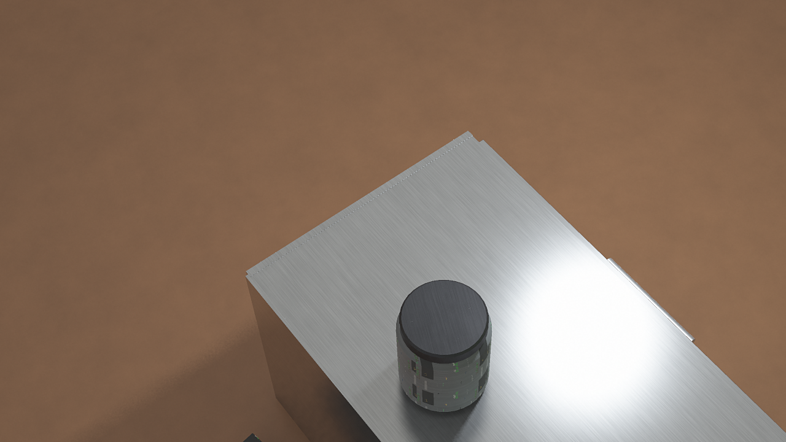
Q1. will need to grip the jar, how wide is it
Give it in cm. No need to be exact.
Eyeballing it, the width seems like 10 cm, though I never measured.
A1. approximately 8 cm

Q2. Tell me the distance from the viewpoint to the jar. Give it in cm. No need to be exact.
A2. approximately 108 cm

